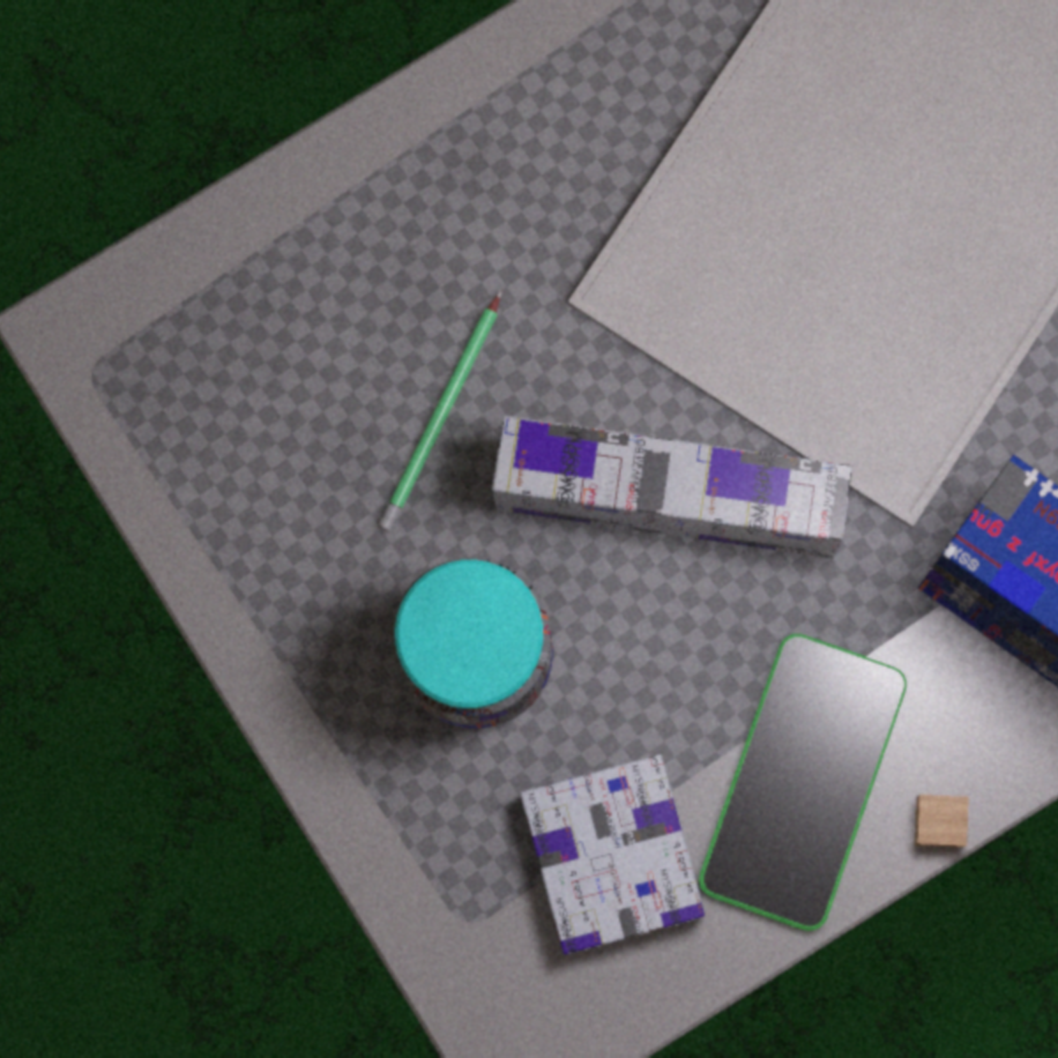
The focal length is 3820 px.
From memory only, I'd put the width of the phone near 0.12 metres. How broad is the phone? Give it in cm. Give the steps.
Depth ~ 195.2 cm
Opposite edges: (741, 760), (866, 804)
Apparent size = sqrt((866 - 741)**2 + (804 - 760)**2) = 133 px
Physical size = depth * apparent size / focal length = 195.2 * 133 / 3820 = 6.8 cm
